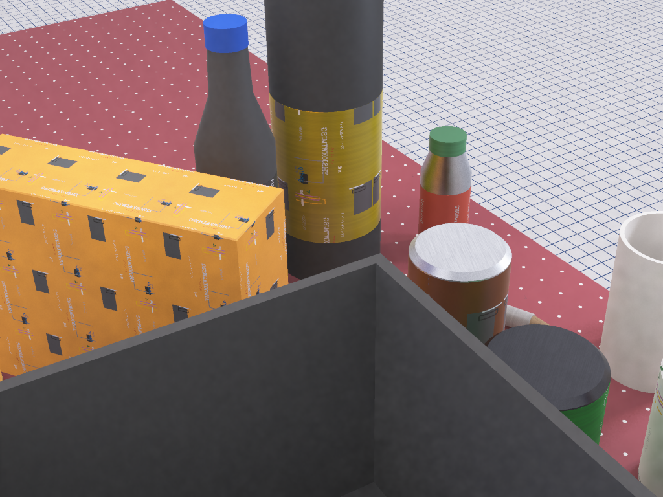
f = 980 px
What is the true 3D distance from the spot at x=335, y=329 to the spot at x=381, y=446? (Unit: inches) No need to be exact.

It comes to 4 in.

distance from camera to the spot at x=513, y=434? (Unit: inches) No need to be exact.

About 18 in from the camera.

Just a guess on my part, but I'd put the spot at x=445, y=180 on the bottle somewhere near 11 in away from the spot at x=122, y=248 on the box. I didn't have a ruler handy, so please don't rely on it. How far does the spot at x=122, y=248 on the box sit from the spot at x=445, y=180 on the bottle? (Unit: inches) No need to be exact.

roughly 12 in

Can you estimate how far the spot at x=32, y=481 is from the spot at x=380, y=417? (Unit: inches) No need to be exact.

They're about 8 in apart.

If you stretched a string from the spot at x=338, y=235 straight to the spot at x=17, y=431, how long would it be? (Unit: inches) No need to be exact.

Somewhere around 15 in.

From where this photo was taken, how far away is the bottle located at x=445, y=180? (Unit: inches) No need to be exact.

Looks like 31 in.

